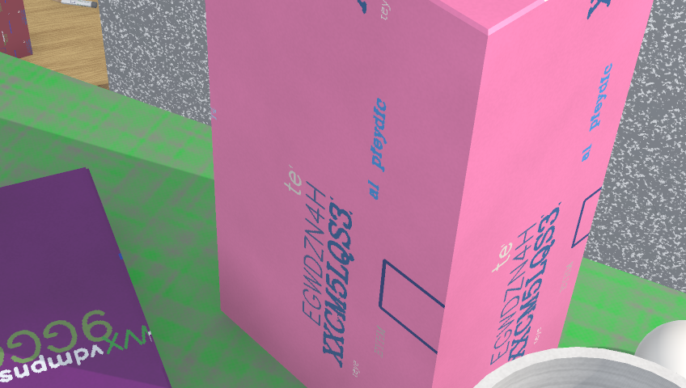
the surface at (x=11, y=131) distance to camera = 45.5 cm
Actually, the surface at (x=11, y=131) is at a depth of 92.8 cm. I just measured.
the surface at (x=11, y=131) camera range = 92.8 cm
